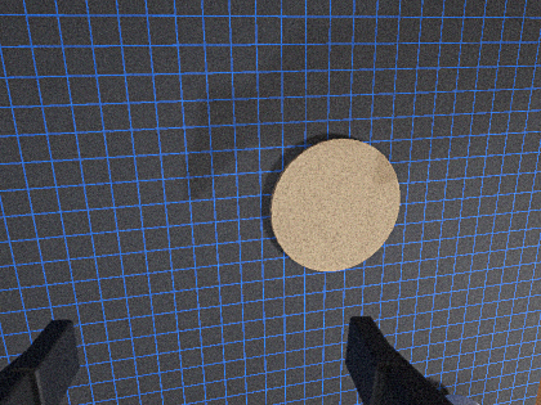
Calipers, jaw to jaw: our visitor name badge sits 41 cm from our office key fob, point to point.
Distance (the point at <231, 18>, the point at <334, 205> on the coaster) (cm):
12
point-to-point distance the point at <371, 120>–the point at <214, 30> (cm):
11
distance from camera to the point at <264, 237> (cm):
20
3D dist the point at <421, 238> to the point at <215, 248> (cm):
14
